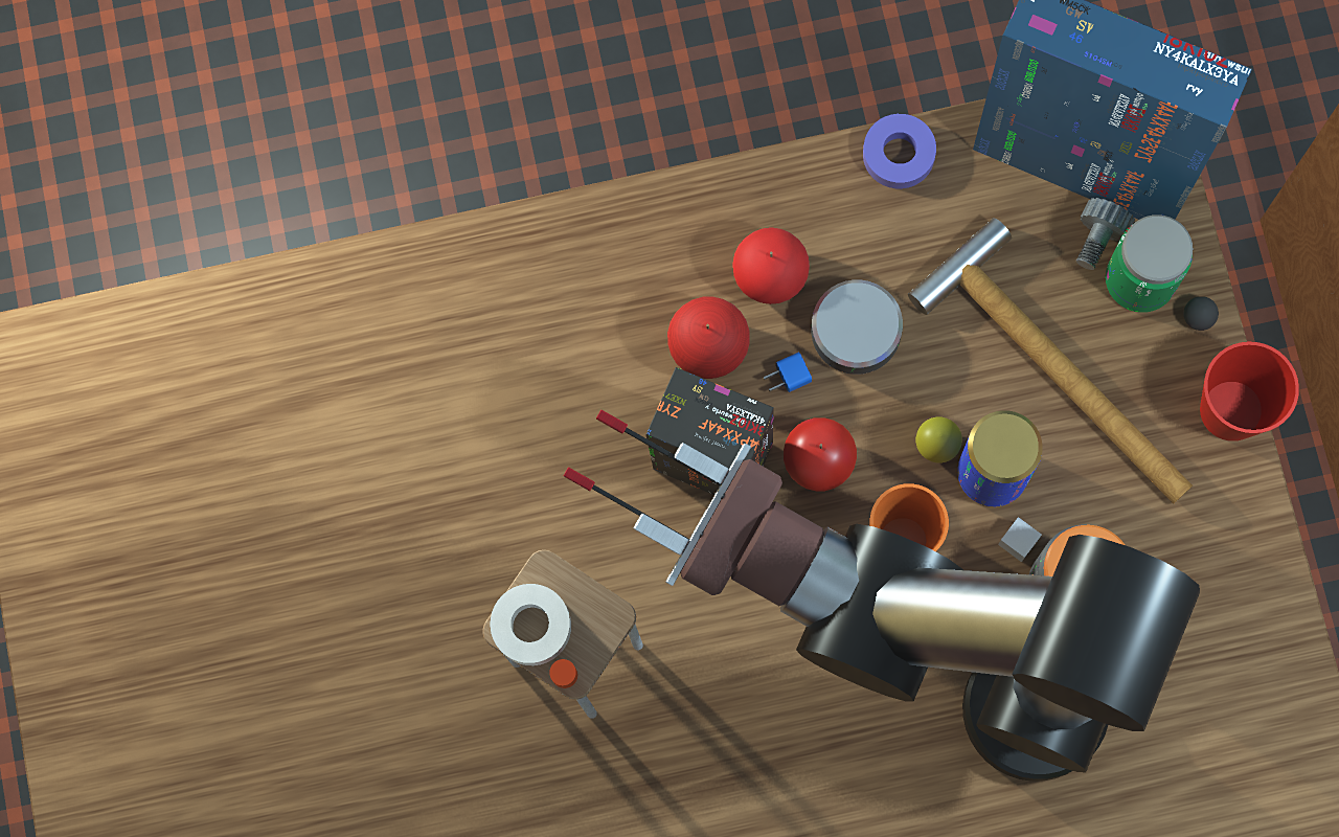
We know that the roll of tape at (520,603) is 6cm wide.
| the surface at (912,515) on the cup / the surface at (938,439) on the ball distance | 7cm |
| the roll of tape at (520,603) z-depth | 183cm |
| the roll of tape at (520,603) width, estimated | 6cm |
